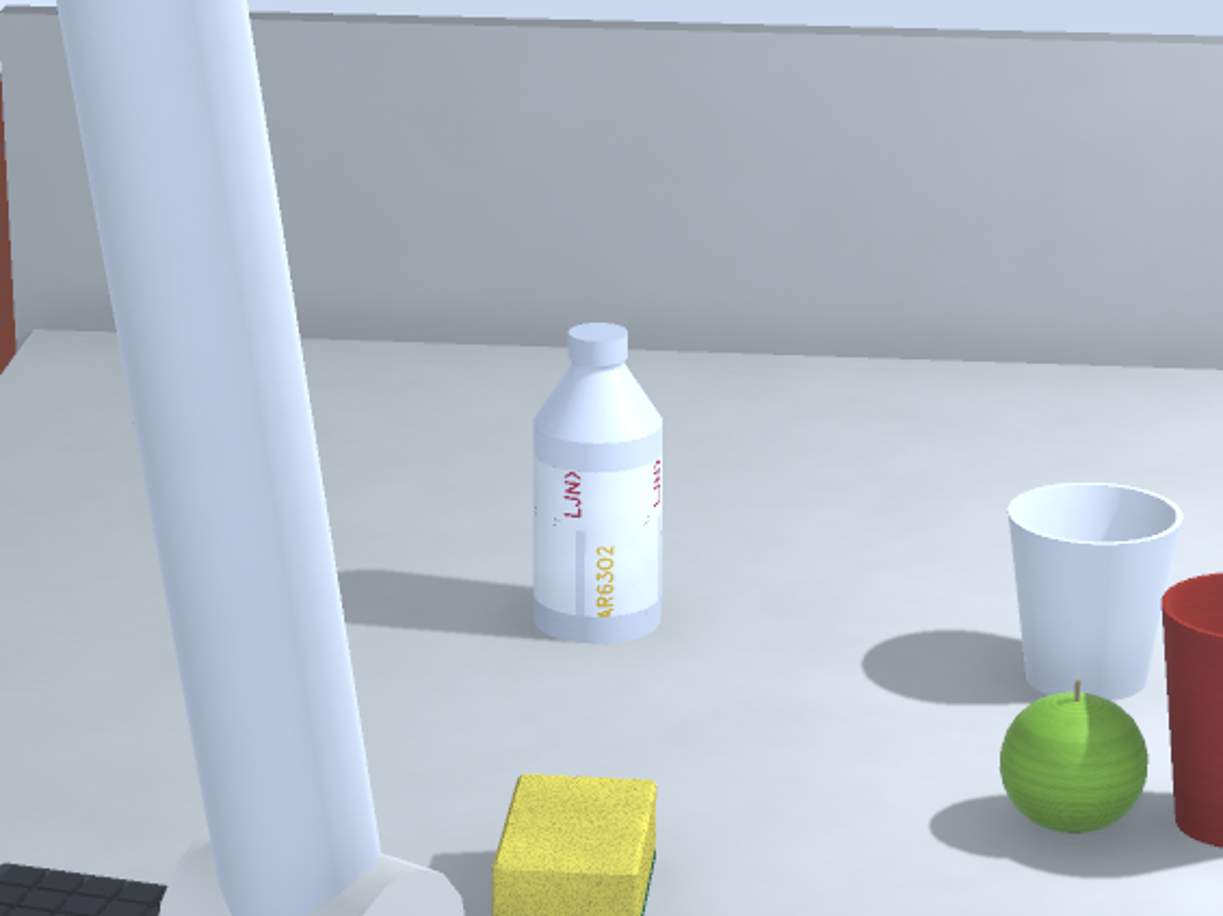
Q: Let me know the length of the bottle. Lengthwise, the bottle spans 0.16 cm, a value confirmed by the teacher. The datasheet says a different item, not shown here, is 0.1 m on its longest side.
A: 0.16 cm can't be right. It looks like about 0.16 m.
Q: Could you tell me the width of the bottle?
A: ~0.06 m.
